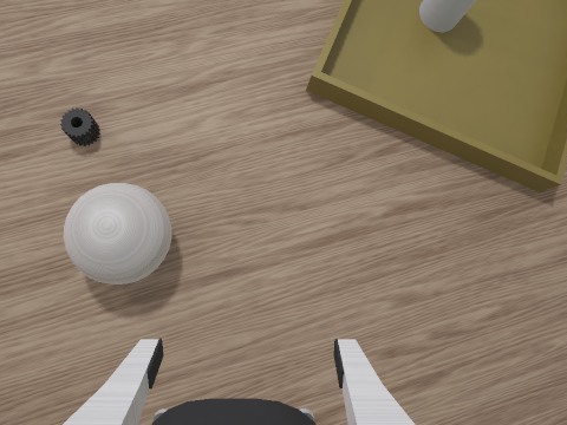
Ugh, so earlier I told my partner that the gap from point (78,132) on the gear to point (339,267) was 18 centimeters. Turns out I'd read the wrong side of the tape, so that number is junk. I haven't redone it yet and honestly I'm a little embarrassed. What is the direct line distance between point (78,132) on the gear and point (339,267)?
21.4 centimeters.
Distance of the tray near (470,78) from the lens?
38.8 centimeters.
